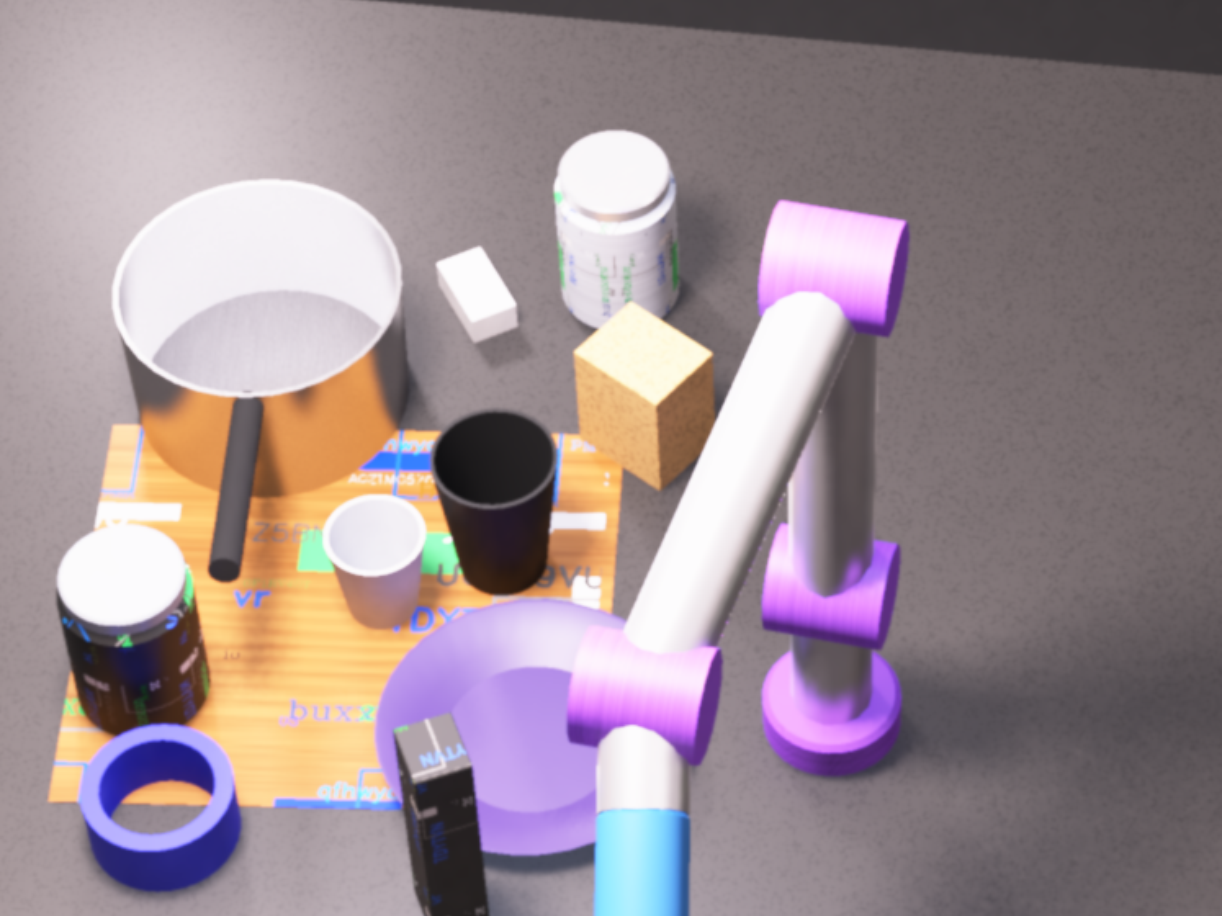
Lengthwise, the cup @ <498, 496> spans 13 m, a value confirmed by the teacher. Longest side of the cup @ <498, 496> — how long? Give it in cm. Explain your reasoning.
13 m can't be right, so I'll go by the picture.
Distance from the camera ≈ 301.4 cm
Endpoints: (493, 409), (493, 594)
Size in pixels = 594 − 409 = 185 px
Focal length ≈ 4400 px
Actual size = distance from the camera × size in pixels ÷ focal length = 301.4 × 185 ÷ 4400 = 12.7 cm
